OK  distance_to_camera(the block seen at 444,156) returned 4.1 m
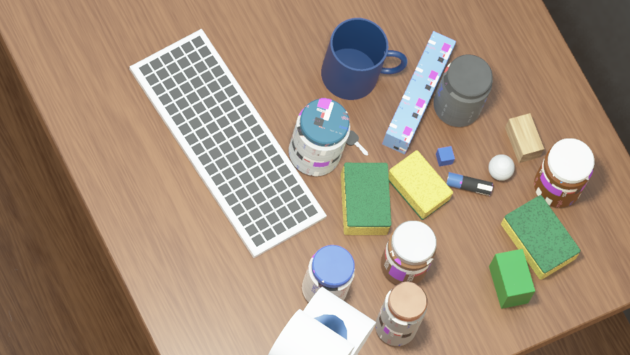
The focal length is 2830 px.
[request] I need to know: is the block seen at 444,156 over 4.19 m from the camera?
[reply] No.
